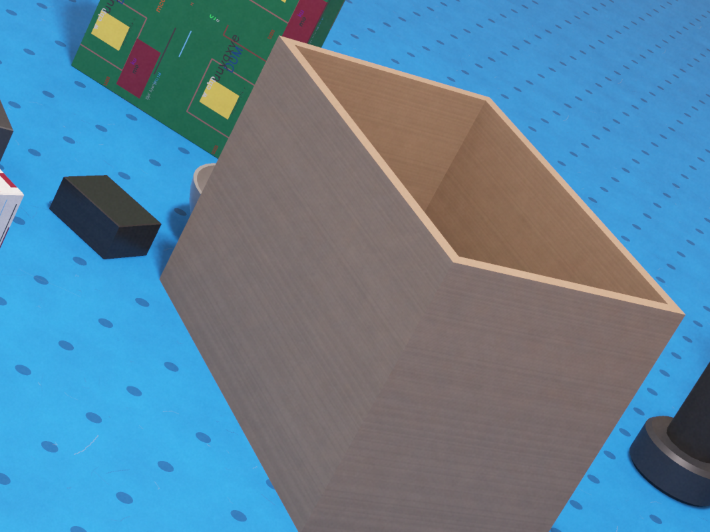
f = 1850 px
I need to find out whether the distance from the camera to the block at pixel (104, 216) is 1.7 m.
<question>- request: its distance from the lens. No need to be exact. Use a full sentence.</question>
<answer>Relative to the camera, the block at pixel (104, 216) sits at a depth of 1.4 m.</answer>
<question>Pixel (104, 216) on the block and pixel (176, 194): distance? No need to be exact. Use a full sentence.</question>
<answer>Measured point to point, pixel (104, 216) on the block and pixel (176, 194) are 0.2 m apart.</answer>
